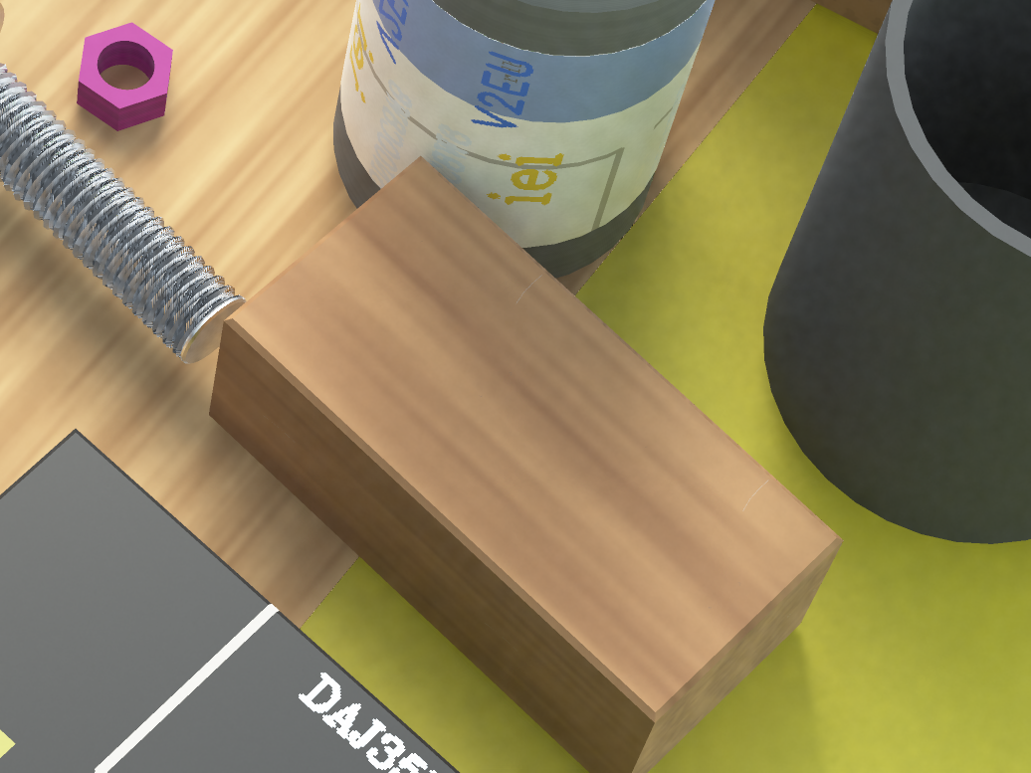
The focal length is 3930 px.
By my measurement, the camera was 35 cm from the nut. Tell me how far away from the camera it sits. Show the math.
Depth ≈ 35.0 cm (from the question)
No estimate is needed, so the answer is 35.0 cm.
